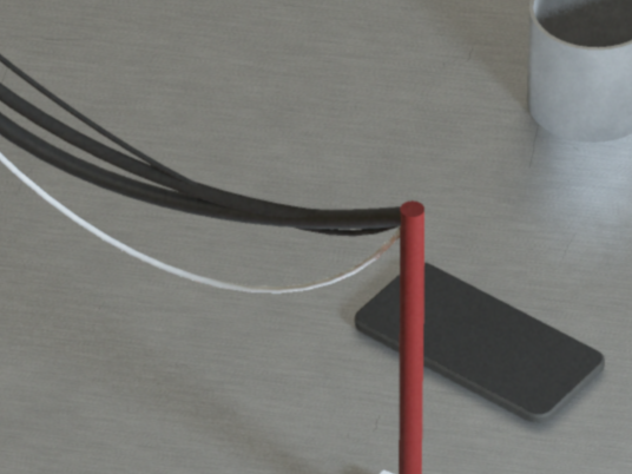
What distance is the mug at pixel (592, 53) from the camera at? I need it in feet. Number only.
10.8

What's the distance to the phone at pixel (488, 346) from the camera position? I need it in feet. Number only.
10.5

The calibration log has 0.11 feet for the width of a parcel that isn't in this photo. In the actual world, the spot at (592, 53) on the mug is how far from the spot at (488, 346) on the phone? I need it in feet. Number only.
0.8

